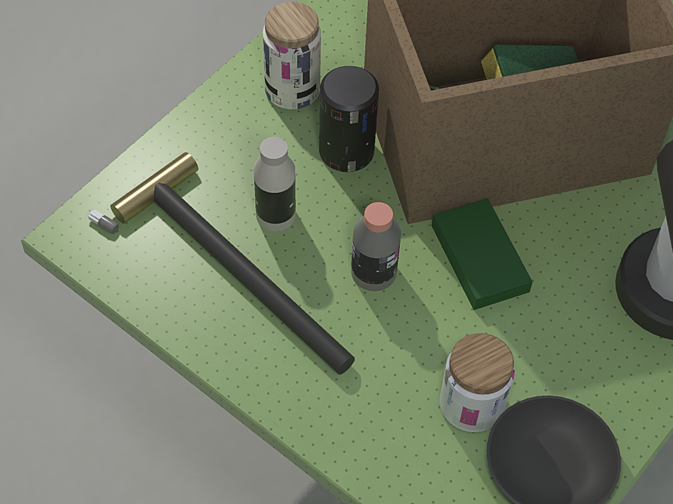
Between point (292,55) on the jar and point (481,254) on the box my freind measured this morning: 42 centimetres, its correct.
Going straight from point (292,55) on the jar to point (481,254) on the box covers 42 centimetres.
